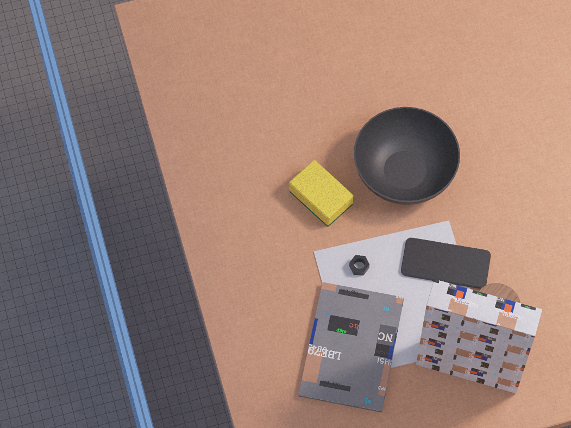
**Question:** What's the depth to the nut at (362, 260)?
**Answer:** 11.4 feet

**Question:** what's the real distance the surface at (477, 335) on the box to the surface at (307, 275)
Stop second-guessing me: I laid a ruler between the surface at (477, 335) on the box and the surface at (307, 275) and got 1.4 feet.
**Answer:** 1.4 feet

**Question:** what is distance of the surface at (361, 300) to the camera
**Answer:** 11.7 feet

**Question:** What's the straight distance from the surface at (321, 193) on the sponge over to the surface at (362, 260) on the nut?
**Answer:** 0.5 feet

